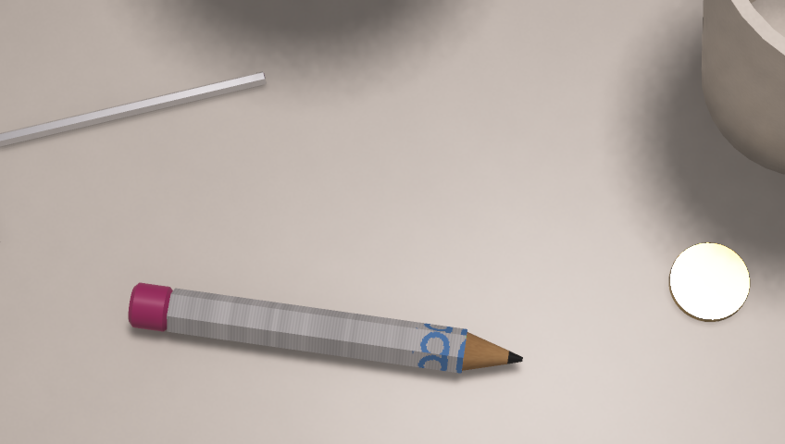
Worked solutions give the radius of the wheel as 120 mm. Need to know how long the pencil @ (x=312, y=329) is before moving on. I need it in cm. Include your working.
Distance from the camera ≈ 48.7 cm
Opposite edges: (130, 304), (522, 360)
Apparent size = √((522 − 130)² + (360 − 304)²) = 396 px
Focal length ≈ 2120 px
Real size = distance from the camera × apparent size / focal length = 48.7 × 396 / 2120 = 9.1 cm
